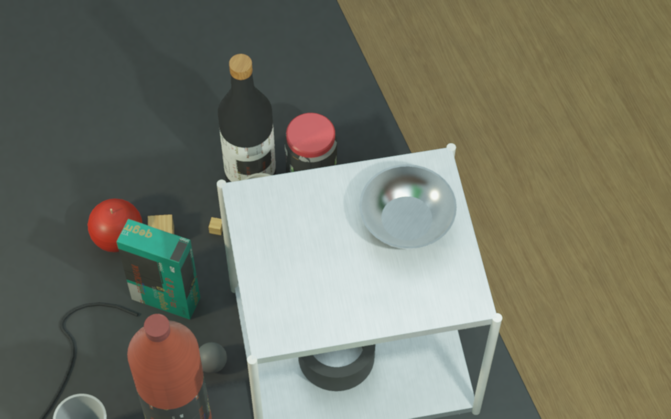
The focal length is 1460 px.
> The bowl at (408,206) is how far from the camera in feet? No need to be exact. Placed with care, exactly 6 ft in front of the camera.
6 ft.
